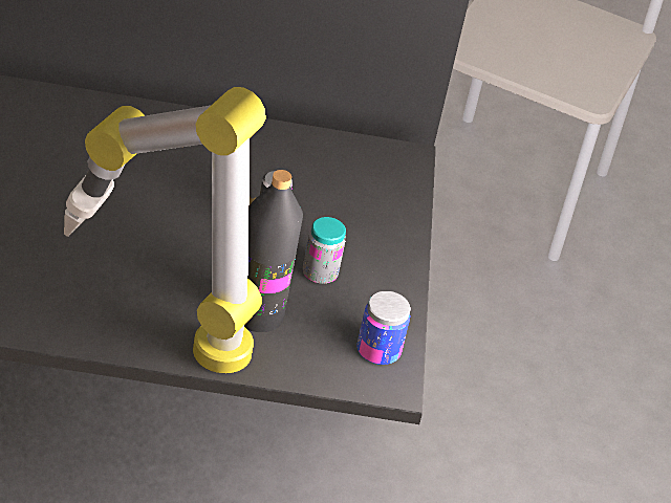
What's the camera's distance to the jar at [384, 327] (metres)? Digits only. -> 3.18
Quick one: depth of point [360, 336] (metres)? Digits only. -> 3.24
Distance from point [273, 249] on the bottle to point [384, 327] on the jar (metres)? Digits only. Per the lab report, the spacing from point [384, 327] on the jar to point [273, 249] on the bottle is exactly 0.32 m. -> 0.32
